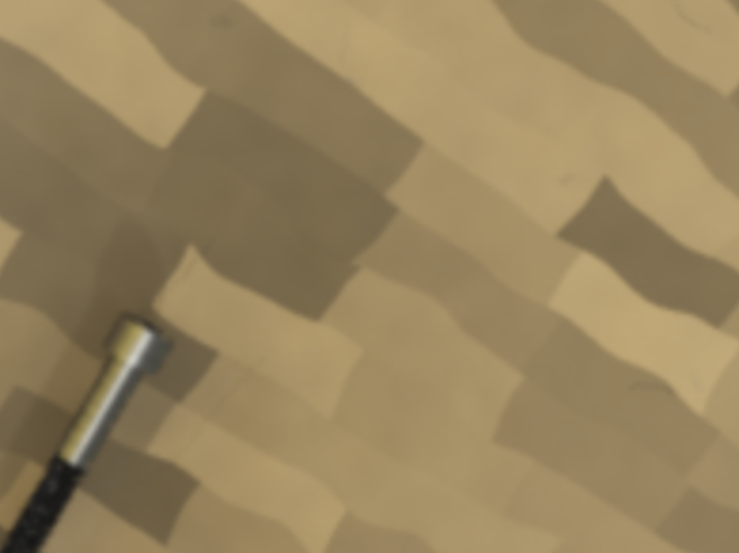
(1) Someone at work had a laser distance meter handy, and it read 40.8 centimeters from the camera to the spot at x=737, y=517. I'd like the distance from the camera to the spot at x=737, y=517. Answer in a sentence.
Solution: The spot at x=737, y=517 is at a depth of 40.8 centimeters.
